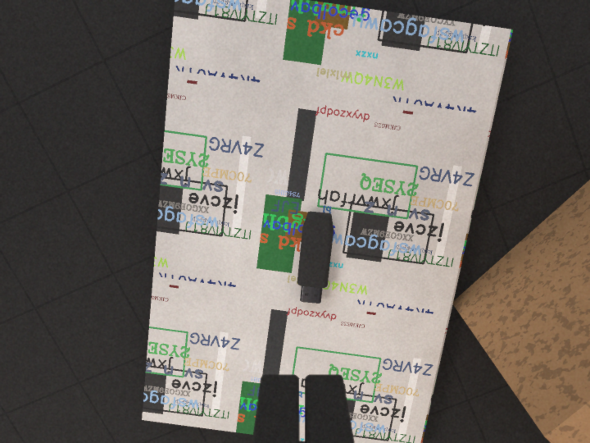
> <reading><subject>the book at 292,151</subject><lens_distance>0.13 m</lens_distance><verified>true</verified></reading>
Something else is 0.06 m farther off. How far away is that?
0.19 m
